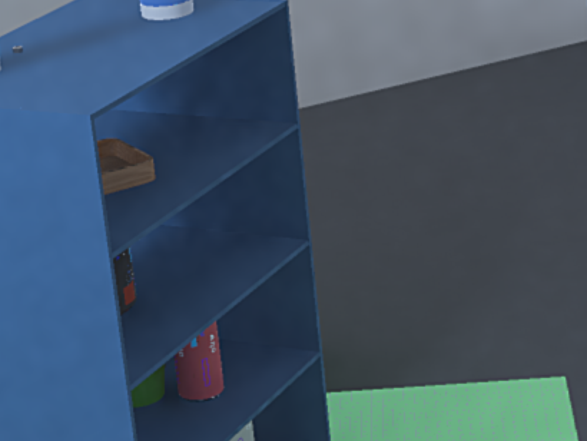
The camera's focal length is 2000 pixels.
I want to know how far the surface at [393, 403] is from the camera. 2.61 m
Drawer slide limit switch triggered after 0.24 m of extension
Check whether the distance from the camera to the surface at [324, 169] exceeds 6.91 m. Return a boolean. False
